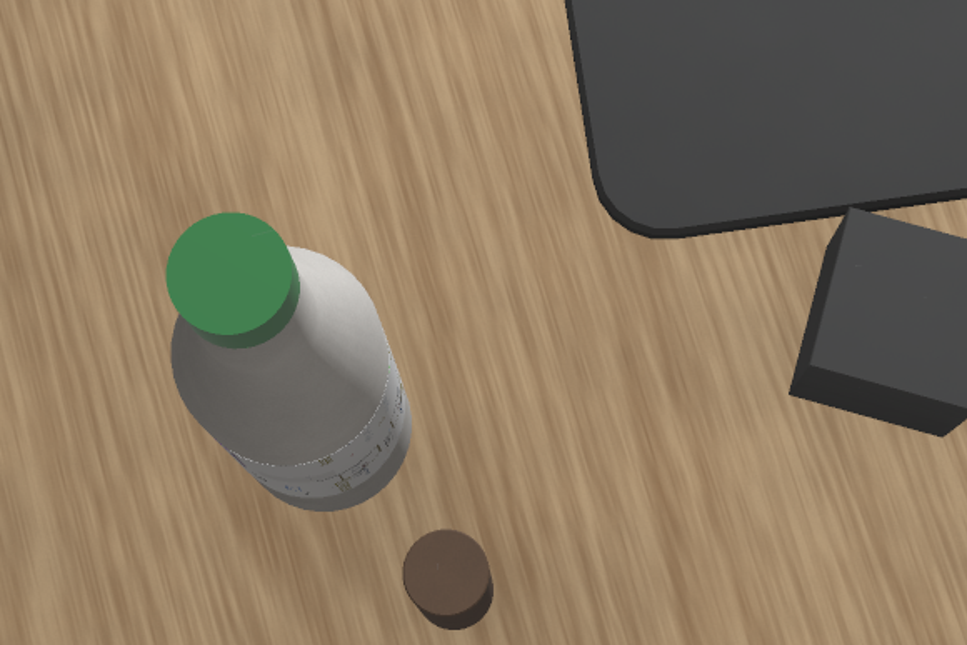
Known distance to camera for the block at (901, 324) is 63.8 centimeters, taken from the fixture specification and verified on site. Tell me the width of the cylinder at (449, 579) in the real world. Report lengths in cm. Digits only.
2.5
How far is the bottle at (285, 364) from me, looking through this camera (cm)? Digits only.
50.8
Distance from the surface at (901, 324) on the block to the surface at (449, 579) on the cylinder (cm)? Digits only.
16.3
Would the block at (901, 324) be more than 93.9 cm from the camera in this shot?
Nope.
